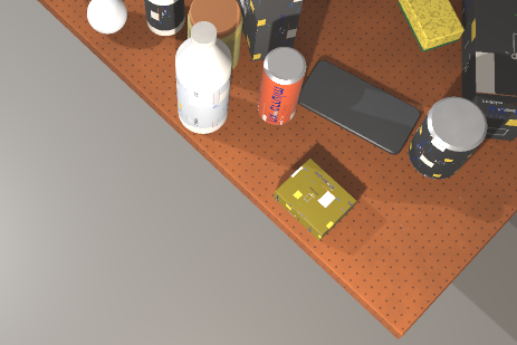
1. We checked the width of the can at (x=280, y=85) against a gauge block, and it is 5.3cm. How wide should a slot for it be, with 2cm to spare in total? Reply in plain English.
Going by the figure you gave, it's 7.3cm.
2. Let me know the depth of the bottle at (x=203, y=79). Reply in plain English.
The bottle at (x=203, y=79) is at a depth of 104.9cm.
